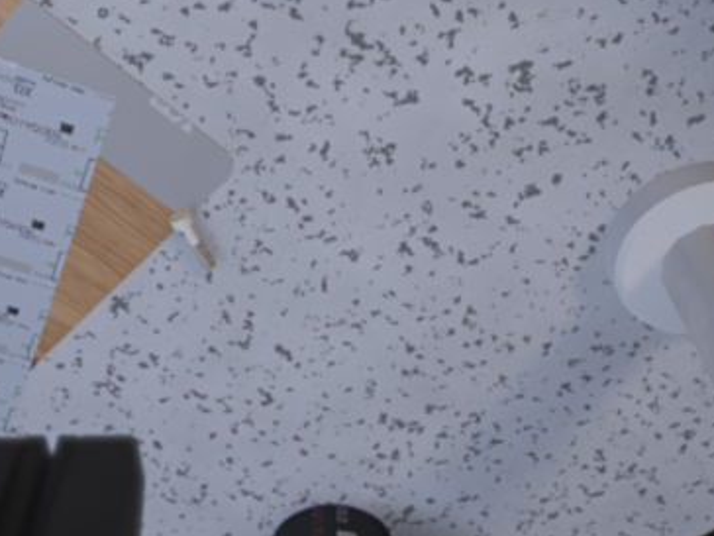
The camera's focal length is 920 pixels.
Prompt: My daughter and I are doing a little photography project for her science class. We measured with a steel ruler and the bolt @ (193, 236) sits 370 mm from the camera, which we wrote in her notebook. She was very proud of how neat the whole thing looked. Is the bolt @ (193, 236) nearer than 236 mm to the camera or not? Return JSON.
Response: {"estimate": false}

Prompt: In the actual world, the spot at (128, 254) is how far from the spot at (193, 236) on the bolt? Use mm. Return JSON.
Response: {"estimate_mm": 32}

